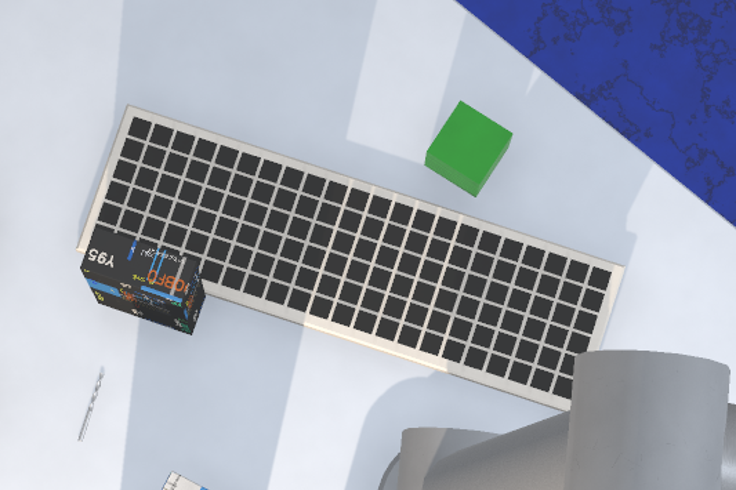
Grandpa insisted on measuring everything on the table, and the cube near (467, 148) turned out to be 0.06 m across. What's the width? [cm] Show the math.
True span = 6.0 cm, as given
So the width is 6.0 cm.
